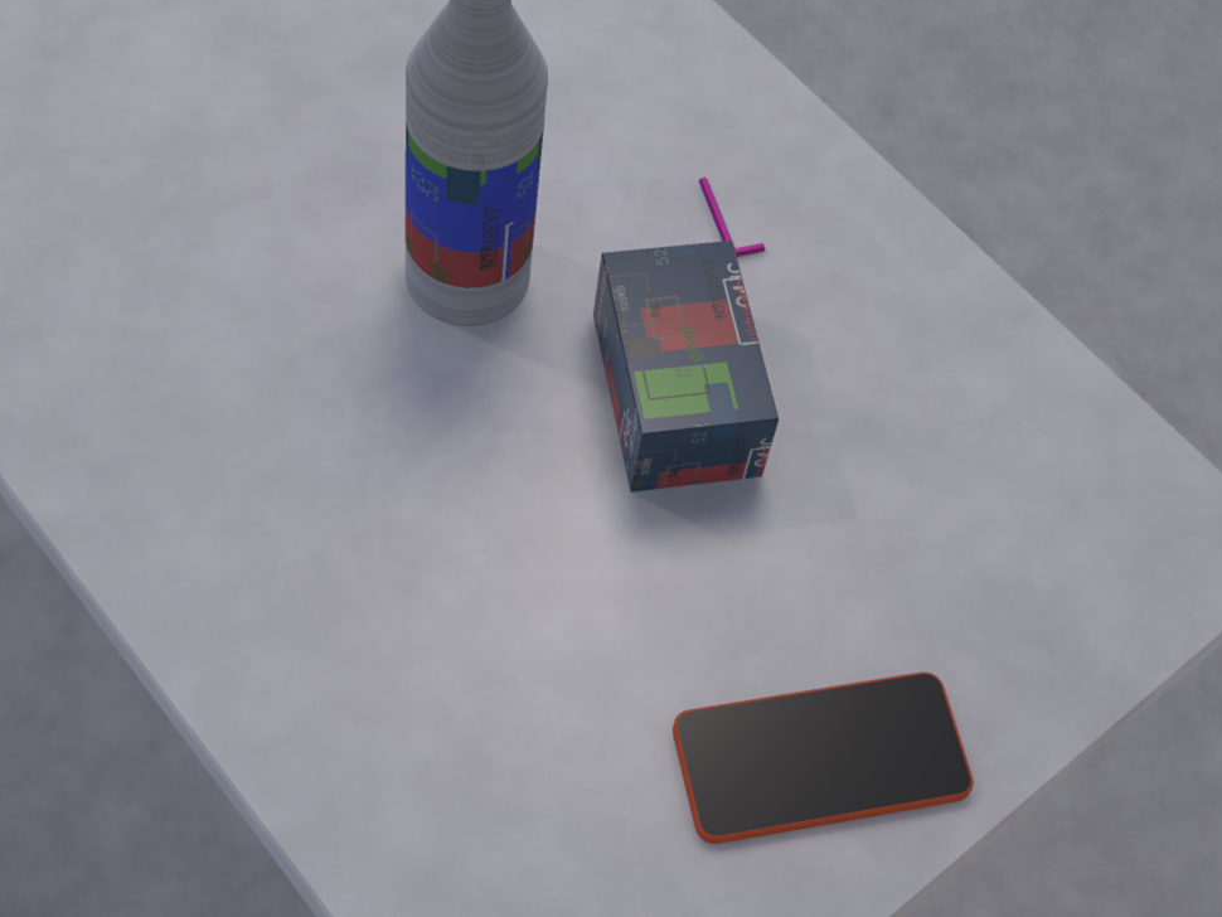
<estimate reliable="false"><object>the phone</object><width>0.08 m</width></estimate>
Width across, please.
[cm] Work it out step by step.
Distance ≈ 108.6 cm
Edge pixels: (811, 689), (834, 823)
Size in pixels = √((834 - 811)² + (823 - 689)²) = 136 px
Focal length ≈ 2050 px
Actual size = distance × size in pixels / focal length = 108.6 × 136 / 2050 = 7.2 cm
